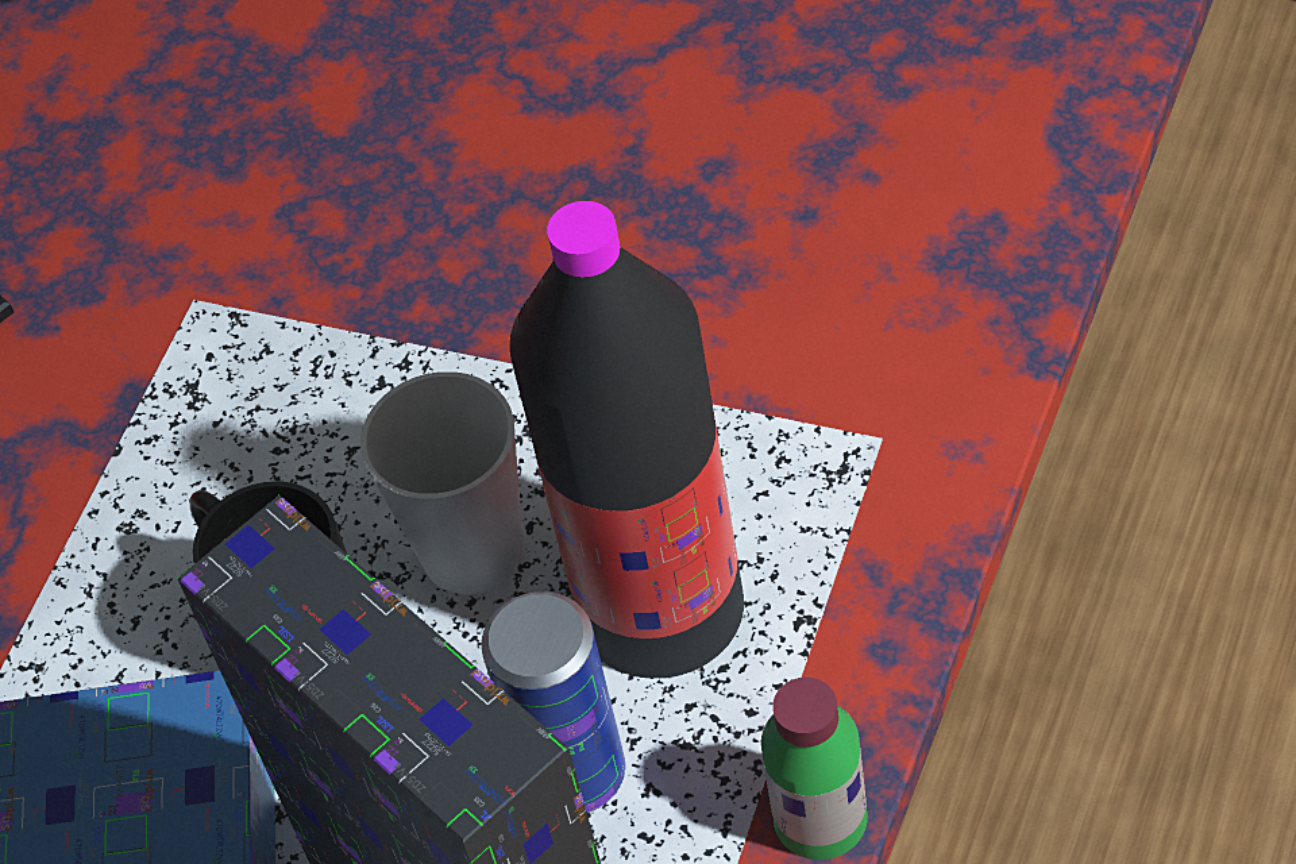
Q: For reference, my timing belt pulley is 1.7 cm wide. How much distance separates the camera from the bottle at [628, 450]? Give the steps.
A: Actual size ~ 8.6 cm
Endpoints: (535, 454), (714, 424)
Apparent size = sqrt((714 - 535)**2 + (454 - 424)**2) = 181 px
Focal length ~ 2800 px
Depth = focal length * actual size / apparent size = 2800 * 8.6 / 181 = 133.0 cm
